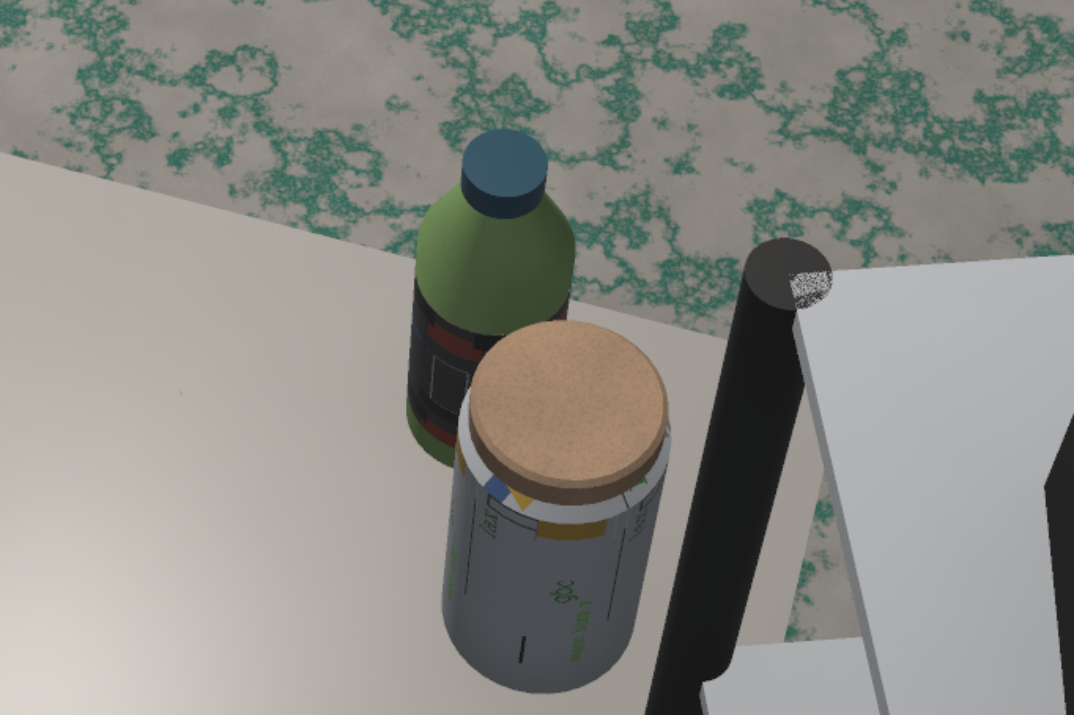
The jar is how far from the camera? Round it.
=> about 97 cm
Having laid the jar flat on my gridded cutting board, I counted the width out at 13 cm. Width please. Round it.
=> 13 cm
